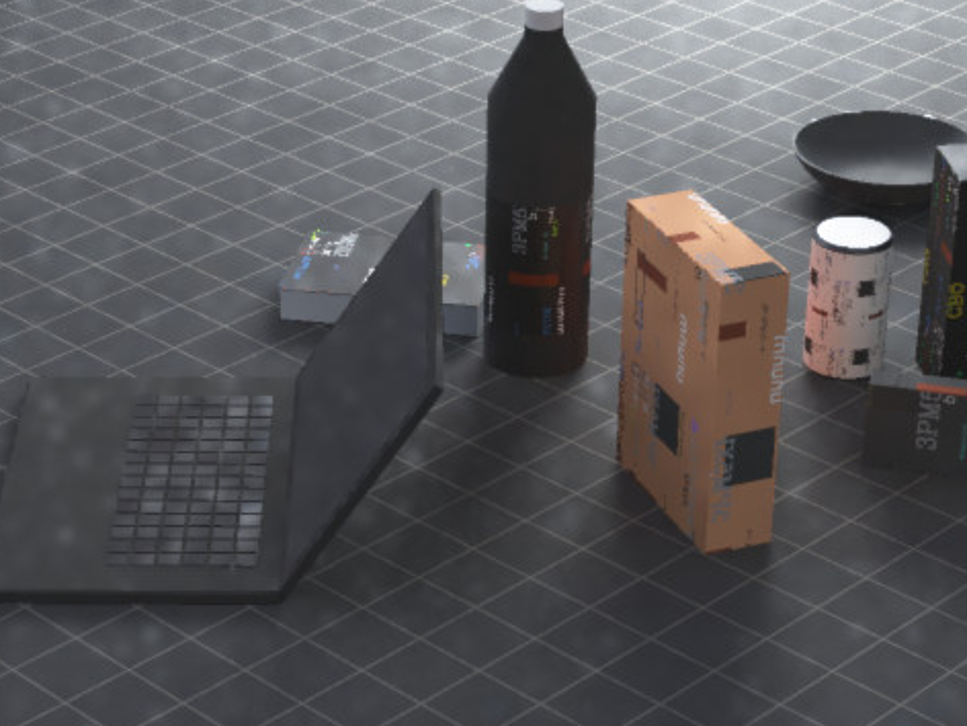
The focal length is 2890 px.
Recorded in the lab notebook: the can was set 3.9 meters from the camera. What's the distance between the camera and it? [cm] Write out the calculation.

Depth ≈ 390.0 cm (given)
There's nothing to calculate: the depth is 390.0 cm.
